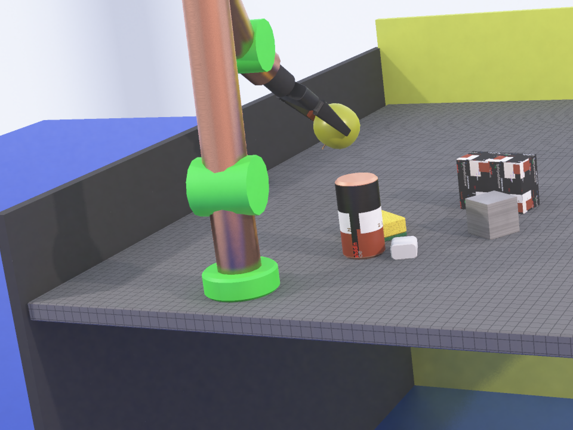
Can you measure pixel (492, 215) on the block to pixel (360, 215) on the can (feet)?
0.7

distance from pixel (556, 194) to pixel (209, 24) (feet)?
2.4

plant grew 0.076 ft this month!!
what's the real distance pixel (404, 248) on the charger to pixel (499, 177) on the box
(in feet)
0.9

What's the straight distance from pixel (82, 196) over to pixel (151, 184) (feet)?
0.7

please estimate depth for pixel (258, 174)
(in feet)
5.8

